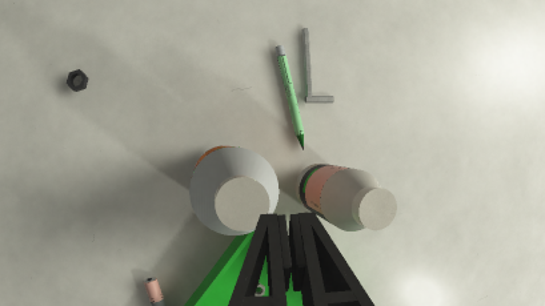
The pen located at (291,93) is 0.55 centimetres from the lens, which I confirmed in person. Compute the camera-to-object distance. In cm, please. I think there's been a mix-up: it looks like 35.7 centimetres, not 0.55 centimetres.
